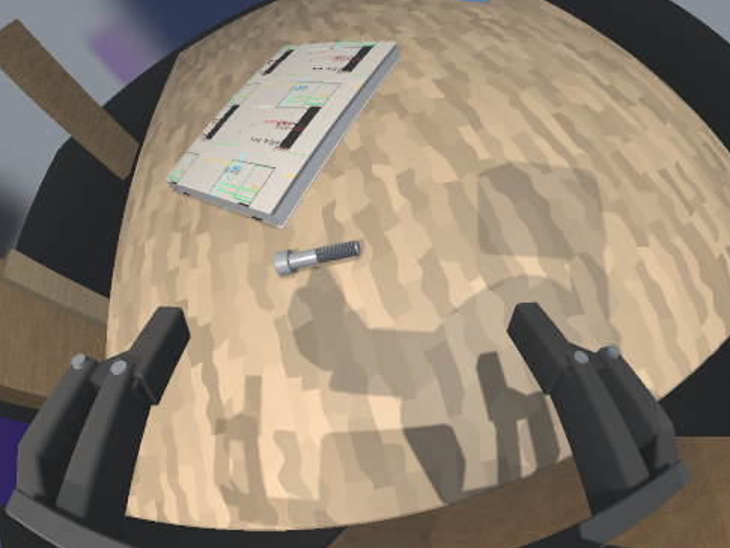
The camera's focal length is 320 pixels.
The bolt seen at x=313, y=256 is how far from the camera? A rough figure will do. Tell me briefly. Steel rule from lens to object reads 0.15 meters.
0.15 meters from the camera.

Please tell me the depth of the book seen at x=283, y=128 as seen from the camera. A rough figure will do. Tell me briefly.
0.19 meters.

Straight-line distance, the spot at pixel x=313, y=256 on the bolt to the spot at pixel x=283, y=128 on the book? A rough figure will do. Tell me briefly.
Straight line: 0.1 meters.

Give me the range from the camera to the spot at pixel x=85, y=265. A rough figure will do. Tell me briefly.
It's 1.24 meters away.

